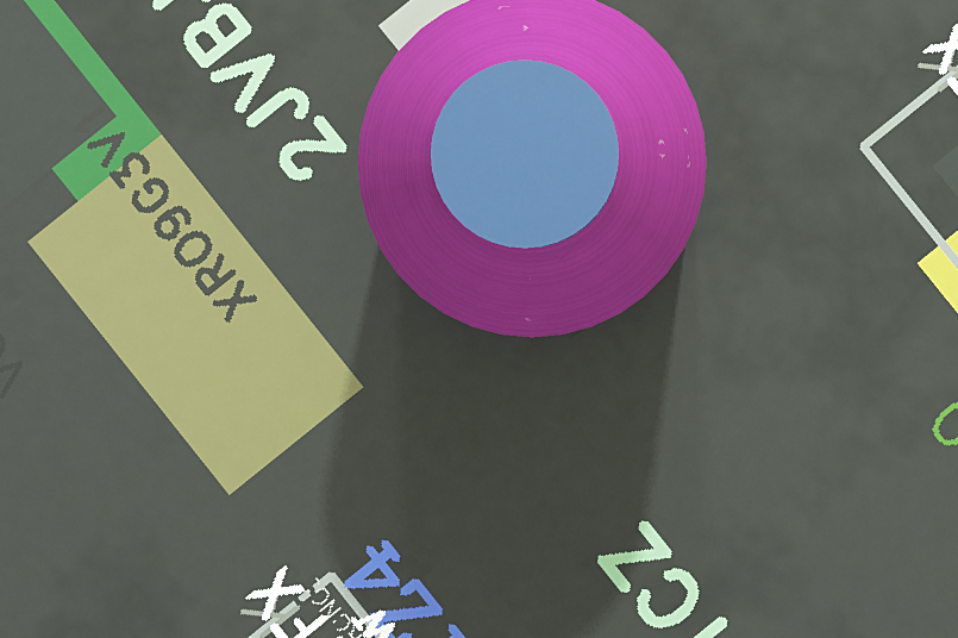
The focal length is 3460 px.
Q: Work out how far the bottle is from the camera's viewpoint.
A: The range from the camera to the bottle is 550 mm.
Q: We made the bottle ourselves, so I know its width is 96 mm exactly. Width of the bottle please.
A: The width of the bottle is 96 mm.
